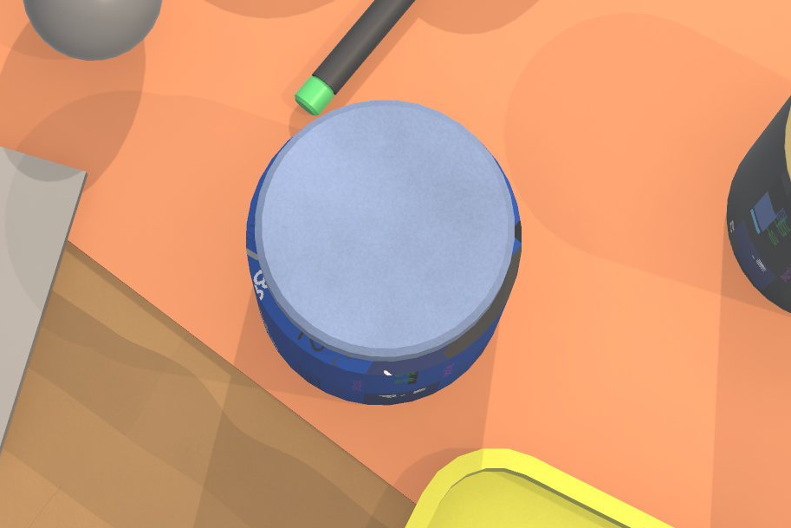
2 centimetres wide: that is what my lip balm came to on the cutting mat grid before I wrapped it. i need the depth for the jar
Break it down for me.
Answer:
Physical span ~ 7.5 cm
Edges: (251, 201), (507, 300)
Span in the image = sqrt((507 - 251)**2 + (300 - 201)**2) = 274 px
Focal length ~ 2720 px
Distance = focal length * physical span / span in the image = 2720 * 7.5 / 274 = 74.5 cm
